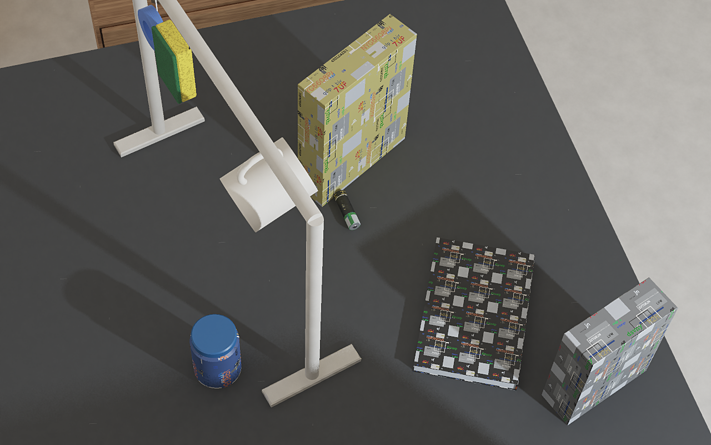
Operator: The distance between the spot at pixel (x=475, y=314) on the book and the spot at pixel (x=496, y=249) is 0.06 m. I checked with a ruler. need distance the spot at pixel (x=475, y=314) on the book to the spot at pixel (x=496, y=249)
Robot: 0.06 m
